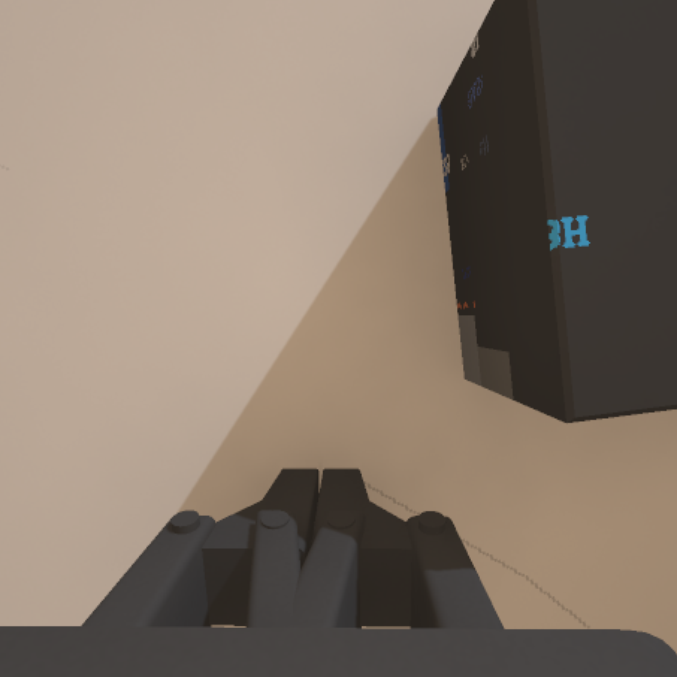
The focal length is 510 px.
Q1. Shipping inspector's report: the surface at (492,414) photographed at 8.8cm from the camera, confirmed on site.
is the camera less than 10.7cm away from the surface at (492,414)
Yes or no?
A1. Yes.

